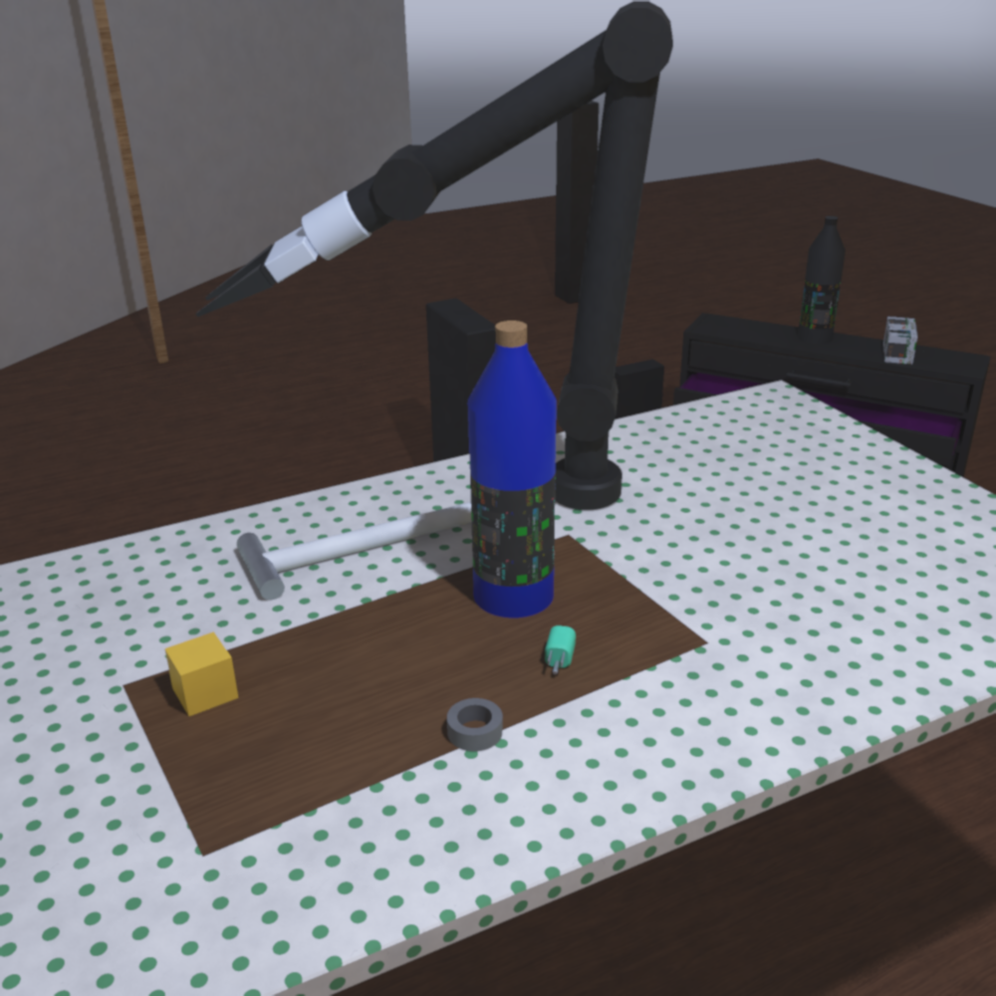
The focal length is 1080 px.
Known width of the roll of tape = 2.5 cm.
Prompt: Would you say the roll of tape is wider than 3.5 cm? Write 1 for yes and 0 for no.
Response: 0

